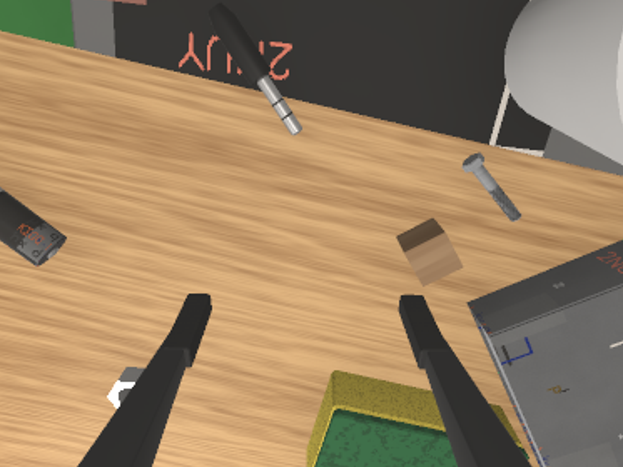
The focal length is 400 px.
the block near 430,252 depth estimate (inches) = 7.7
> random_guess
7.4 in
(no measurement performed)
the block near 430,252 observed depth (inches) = 7.7
